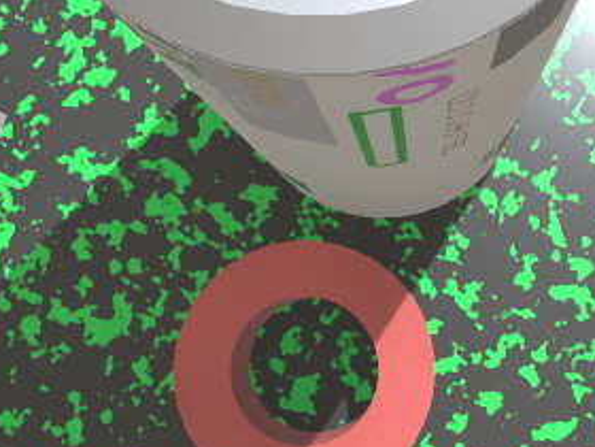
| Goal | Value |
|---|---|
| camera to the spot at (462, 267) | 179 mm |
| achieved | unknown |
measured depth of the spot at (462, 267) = 187 mm
